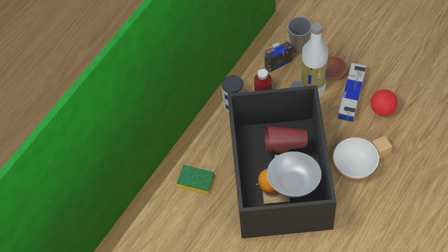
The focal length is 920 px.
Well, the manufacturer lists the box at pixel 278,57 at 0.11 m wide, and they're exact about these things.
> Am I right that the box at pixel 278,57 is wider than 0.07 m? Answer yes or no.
Yes.
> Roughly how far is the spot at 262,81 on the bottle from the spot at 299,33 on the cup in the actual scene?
About 0.29 m.
